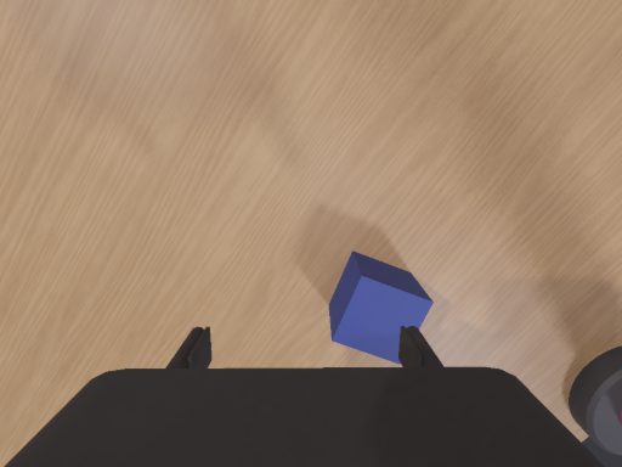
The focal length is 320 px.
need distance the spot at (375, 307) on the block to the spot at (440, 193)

~90 millimetres.

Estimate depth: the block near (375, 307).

~187 millimetres.

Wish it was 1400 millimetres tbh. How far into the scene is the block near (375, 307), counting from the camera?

~187 millimetres.

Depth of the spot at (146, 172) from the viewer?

~213 millimetres.

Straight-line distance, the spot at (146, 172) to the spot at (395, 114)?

~167 millimetres.

